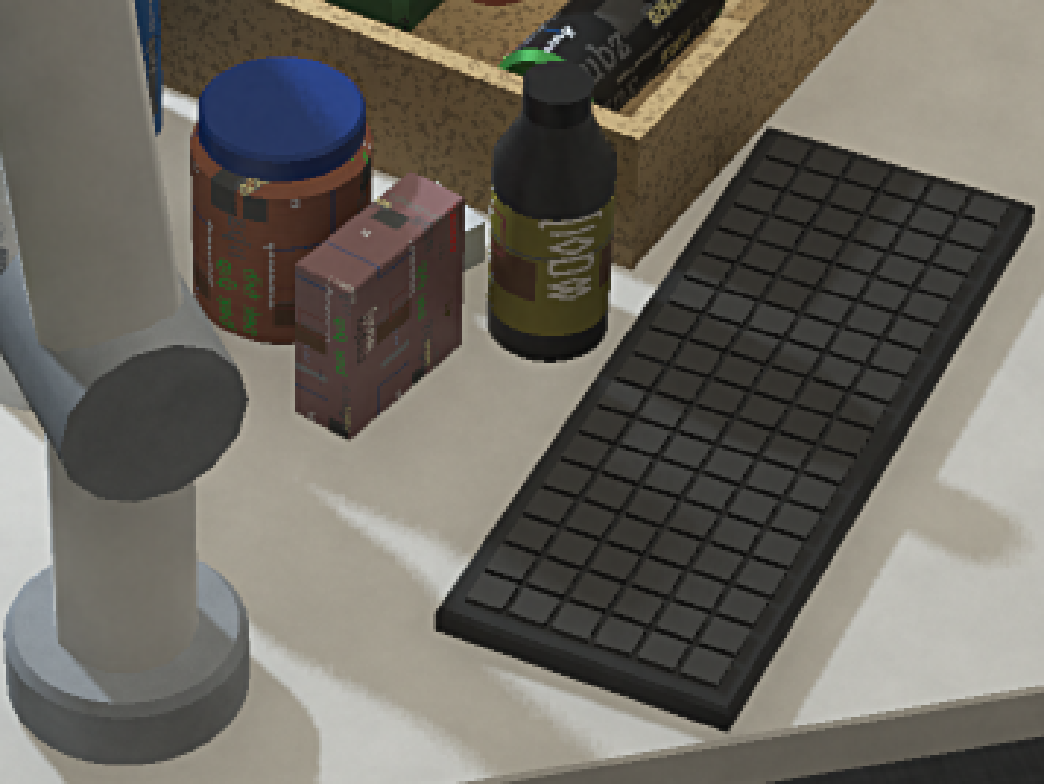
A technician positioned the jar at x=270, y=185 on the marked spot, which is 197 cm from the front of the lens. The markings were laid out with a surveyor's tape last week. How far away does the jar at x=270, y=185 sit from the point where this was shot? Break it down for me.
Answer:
Distance from the camera = 197.0 cm (from the question)
Answer: 197.0 cm
